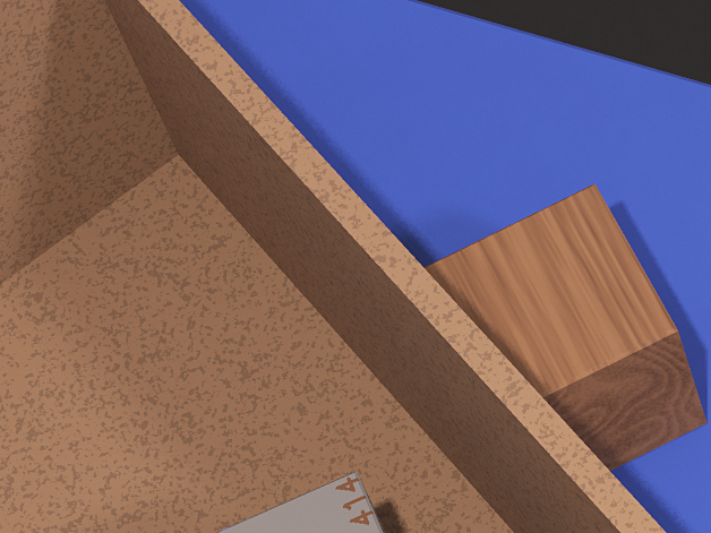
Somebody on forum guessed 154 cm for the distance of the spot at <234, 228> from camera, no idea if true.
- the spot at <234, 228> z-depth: 121 cm
